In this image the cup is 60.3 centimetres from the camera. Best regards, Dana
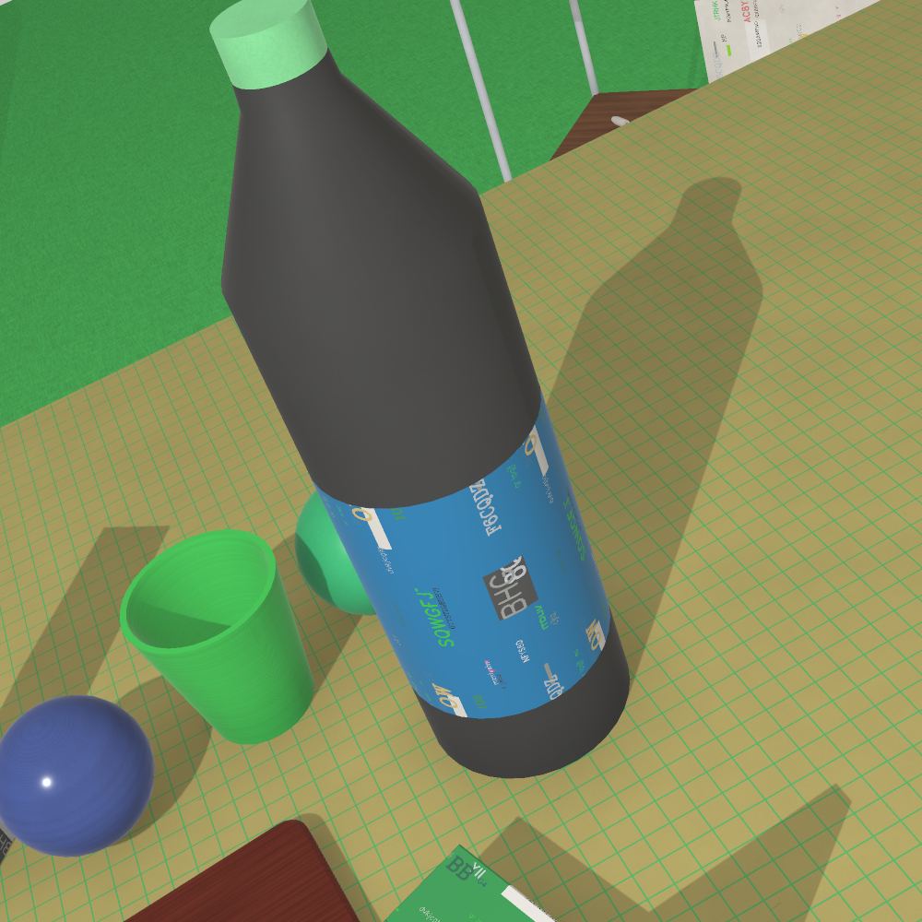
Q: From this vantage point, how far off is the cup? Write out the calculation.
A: Distance ≈ 60.3 cm (from the question)
There's nothing to calculate: the depth is 60.3 cm.
